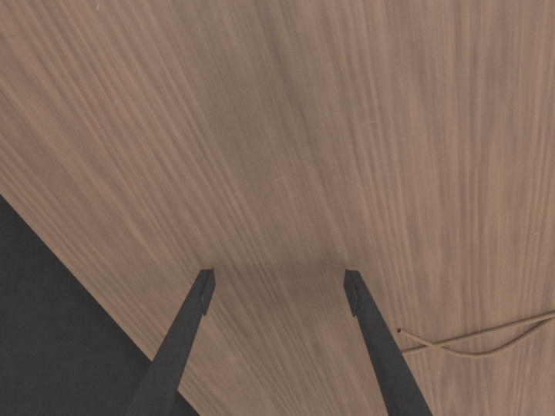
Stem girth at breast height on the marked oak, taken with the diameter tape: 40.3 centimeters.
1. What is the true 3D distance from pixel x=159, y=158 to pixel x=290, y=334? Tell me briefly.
About 13.7 centimeters apart.
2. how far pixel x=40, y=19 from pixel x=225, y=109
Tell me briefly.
Just about 7.4 centimeters.
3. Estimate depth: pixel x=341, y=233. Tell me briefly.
13.9 centimeters, roughly.
